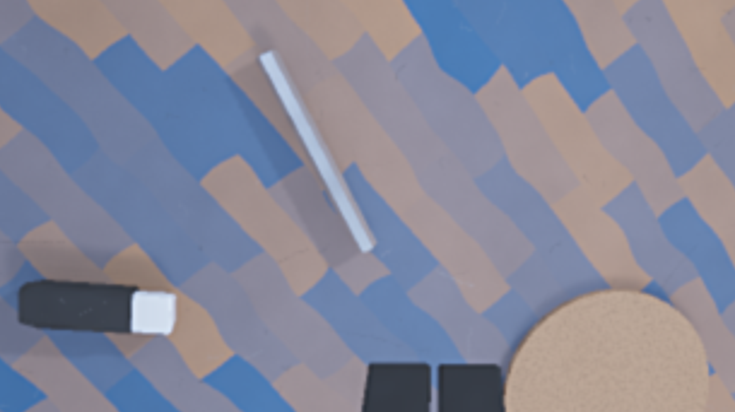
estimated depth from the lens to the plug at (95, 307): 25.5 cm.
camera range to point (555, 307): 27.9 cm.
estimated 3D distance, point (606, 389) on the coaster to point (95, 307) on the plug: 21.4 cm.
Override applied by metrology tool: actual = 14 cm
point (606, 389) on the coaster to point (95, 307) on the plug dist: 14 cm.
